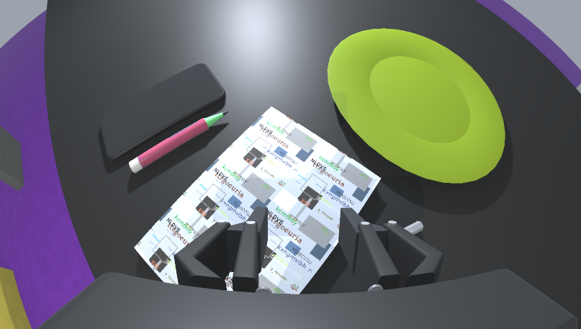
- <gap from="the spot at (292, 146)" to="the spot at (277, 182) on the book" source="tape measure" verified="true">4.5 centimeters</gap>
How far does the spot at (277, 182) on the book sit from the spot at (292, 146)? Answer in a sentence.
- As the crow flies, the spot at (277, 182) on the book to the spot at (292, 146) is 4.5 centimeters.
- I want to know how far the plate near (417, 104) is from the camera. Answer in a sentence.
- The range from the camera to the plate near (417, 104) is 32.9 centimeters.
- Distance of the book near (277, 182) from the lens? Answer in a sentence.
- Seen from the camera, the book near (277, 182) lies at a depth of 26.3 centimeters.
